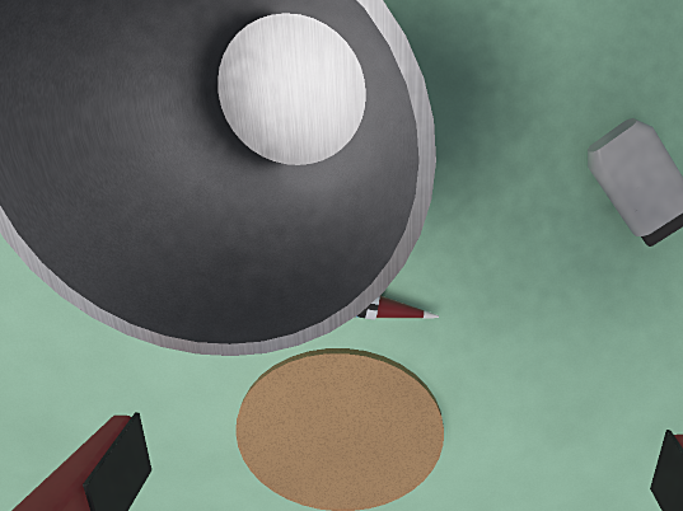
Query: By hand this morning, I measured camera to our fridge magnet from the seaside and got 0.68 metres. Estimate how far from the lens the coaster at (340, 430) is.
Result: I'd say 0.24 metres.
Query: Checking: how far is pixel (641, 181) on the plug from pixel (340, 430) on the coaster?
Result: About 0.17 metres.
